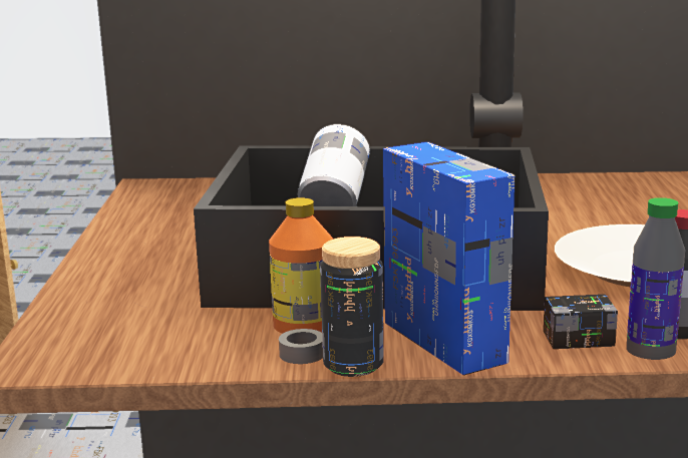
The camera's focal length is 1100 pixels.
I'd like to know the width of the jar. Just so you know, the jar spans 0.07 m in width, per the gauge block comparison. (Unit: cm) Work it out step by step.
Actual size ≈ 7.0 cm (your figure)
Answer: 7.0 cm
